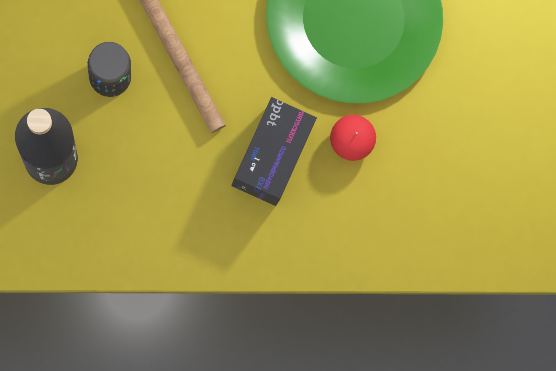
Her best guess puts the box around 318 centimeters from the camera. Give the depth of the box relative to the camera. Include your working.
Real span ≈ 13.8 cm
Edges: (253, 196), (294, 107)
Apparent span = √((294 − 253)² + (196 − 107)²) = 98 px
Focal length ≈ 1720 px
Distance = focal length × real span / apparent span = 1720 × 13.8 / 98 = 242.2 cm
